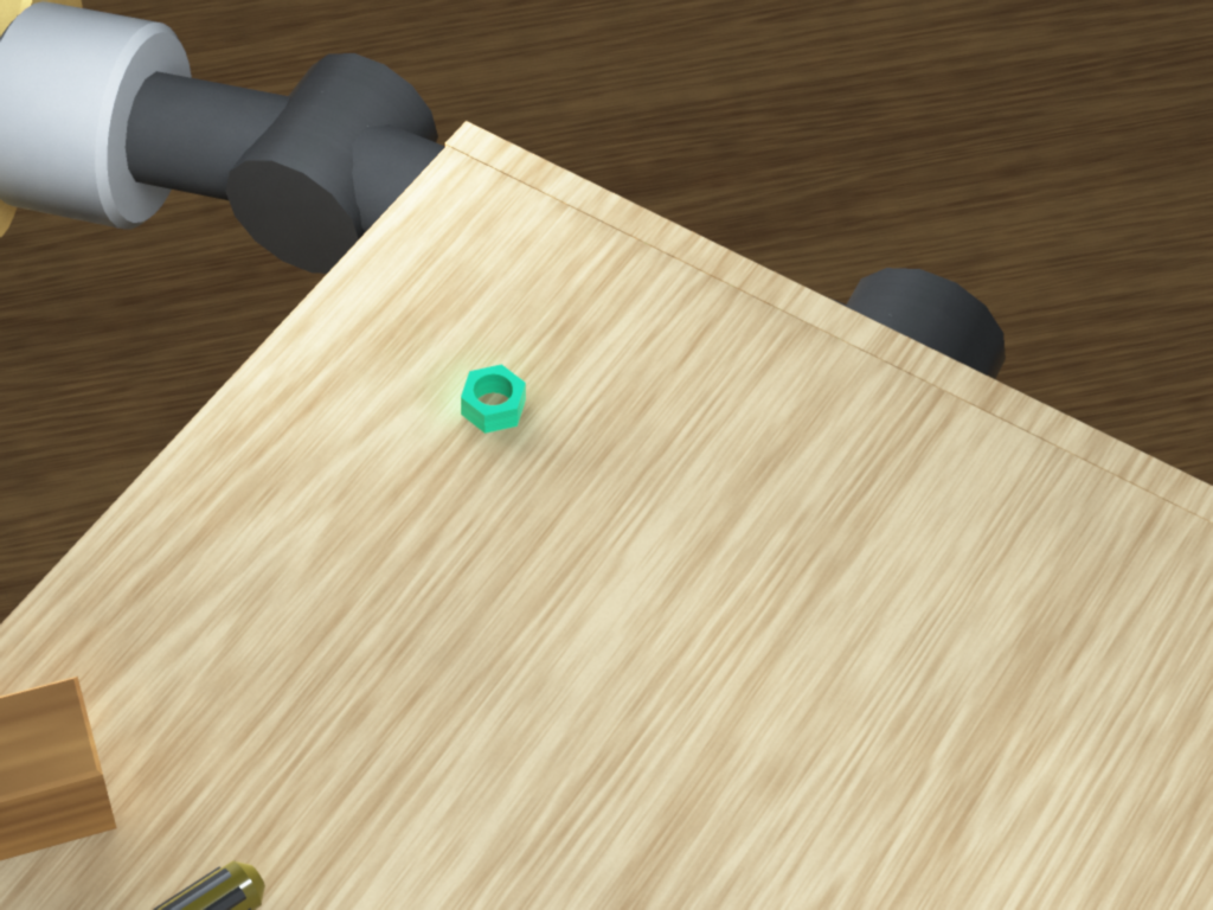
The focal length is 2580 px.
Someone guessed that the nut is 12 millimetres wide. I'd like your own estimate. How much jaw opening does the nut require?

around 14 millimetres

